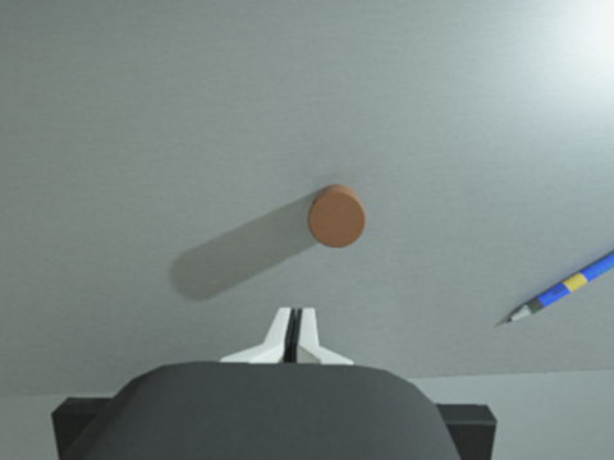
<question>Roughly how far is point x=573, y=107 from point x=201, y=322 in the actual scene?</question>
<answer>Around 34.5 cm, point to point.</answer>
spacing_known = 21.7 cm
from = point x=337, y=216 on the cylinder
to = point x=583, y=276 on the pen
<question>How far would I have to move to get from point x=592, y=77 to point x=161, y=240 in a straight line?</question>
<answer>36.5 cm</answer>
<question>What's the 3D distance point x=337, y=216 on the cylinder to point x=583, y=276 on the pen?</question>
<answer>I'll go with the given 21.7 cm.</answer>
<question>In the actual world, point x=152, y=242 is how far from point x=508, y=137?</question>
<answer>30.3 cm</answer>
